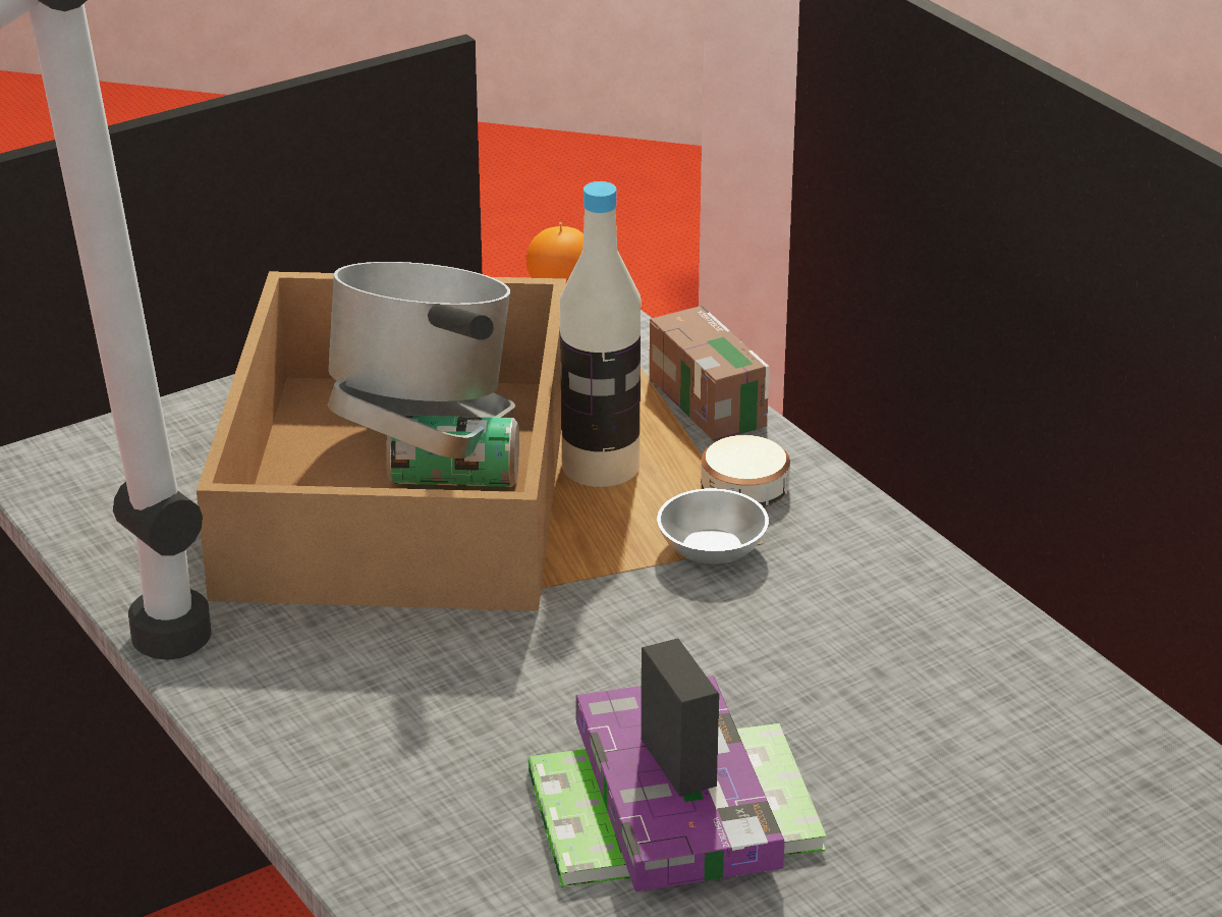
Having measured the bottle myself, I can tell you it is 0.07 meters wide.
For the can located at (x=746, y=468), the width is 0.08 meters.
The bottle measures 0.07 meters across.
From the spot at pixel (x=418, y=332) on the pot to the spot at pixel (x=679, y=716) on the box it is 0.54 meters.
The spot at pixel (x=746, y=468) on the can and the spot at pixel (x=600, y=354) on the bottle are 0.17 meters apart.
